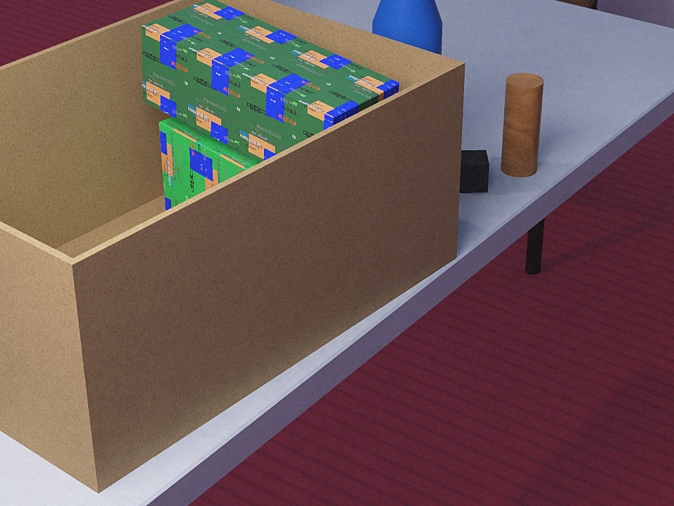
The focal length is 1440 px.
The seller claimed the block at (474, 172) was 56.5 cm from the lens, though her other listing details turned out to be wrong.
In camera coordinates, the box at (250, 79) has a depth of 106.2 cm.
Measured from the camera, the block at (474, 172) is 124.7 cm away.
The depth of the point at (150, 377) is 91.8 cm.
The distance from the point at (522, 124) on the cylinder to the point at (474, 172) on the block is 6 cm.
